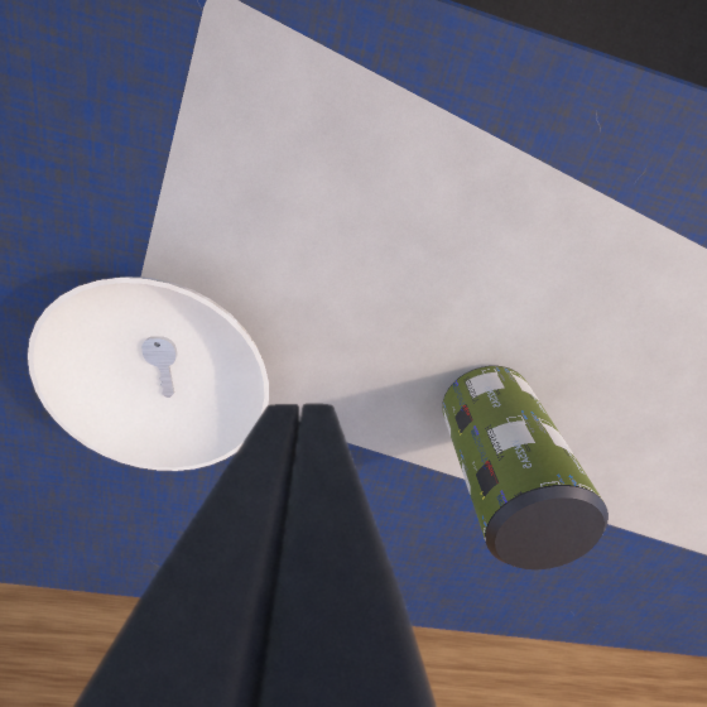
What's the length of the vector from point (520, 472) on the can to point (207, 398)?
Approx. 21.6 centimeters.
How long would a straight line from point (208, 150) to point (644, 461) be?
Approx. 40.7 centimeters.
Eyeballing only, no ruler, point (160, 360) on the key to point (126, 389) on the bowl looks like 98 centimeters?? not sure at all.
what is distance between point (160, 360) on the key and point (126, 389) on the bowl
Approx. 3.9 centimeters.
